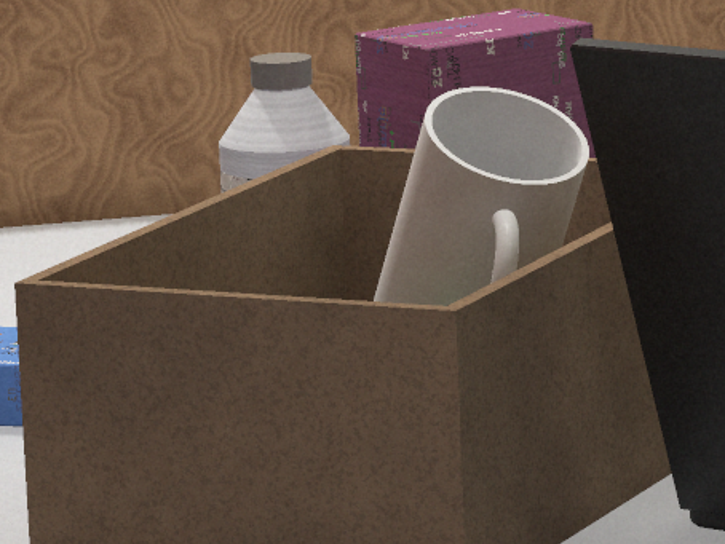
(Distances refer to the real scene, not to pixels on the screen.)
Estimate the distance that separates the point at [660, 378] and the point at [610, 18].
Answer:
approximately 0.8 meters
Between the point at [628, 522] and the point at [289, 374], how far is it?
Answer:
approximately 0.2 meters
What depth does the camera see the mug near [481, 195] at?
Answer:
approximately 2.3 meters
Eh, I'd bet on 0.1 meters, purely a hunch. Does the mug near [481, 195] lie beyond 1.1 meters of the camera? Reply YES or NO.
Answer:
YES
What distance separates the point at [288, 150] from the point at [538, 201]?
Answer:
approximately 0.3 meters
